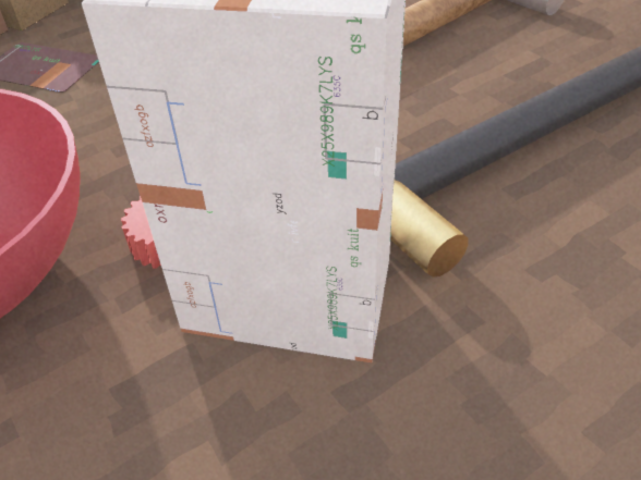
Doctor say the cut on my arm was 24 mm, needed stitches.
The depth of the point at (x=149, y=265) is 339 mm.
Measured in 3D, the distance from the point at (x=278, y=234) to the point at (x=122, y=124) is 70 mm.
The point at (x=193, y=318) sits 296 mm from the camera.
